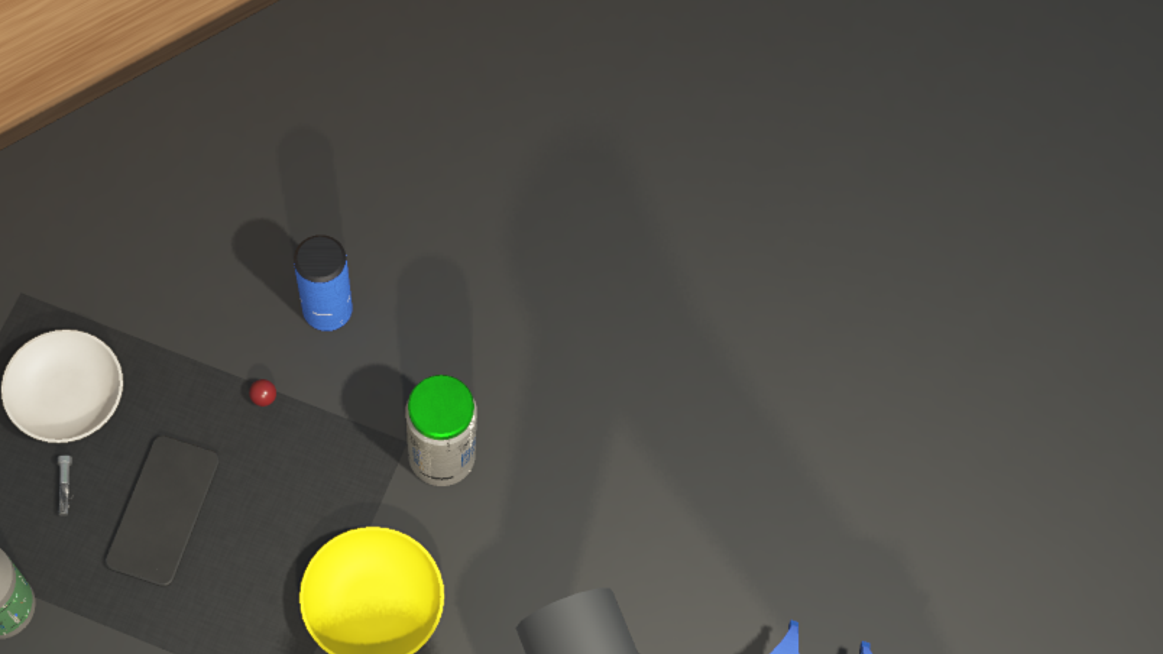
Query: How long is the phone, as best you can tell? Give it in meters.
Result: 0.15 metres
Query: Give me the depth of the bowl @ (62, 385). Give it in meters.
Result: 2.03 metres
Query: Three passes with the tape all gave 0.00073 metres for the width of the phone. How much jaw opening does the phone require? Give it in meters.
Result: Roughly 0.07 metres. The 0.00073 metres figure must have the wrong number or unit.
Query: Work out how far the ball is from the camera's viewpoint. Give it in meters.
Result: 2.01 metres
